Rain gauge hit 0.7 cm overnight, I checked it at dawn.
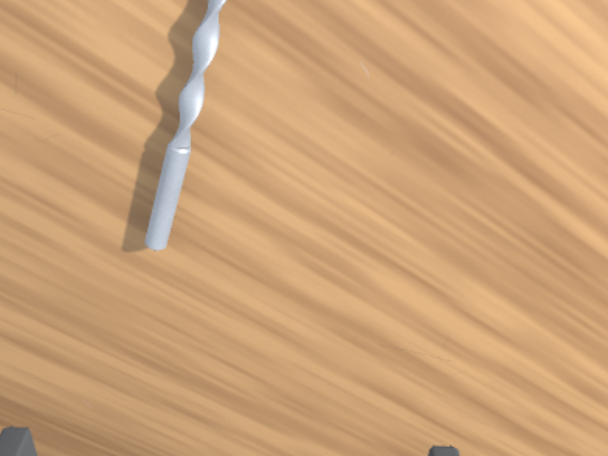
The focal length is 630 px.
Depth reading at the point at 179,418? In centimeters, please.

27.1

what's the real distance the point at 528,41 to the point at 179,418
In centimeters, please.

20

